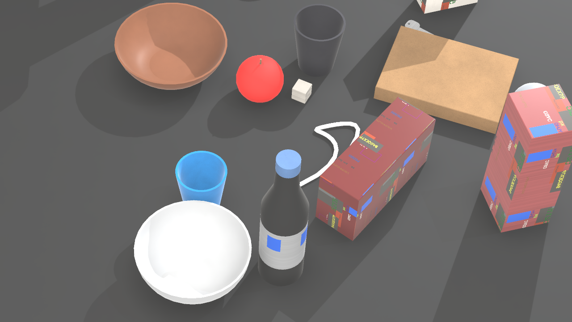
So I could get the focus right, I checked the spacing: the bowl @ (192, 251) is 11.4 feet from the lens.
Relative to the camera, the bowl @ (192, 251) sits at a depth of 11.4 feet.
